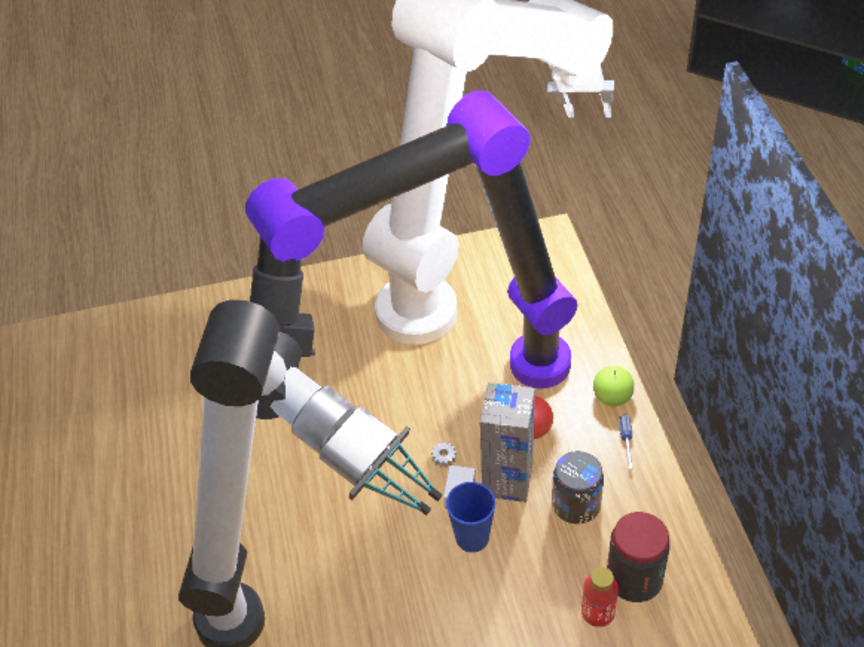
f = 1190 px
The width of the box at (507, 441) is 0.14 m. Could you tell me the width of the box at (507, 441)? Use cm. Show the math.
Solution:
Actual size = 14.0 cm, as given
There's nothing to calculate: the width is 14.0 cm.
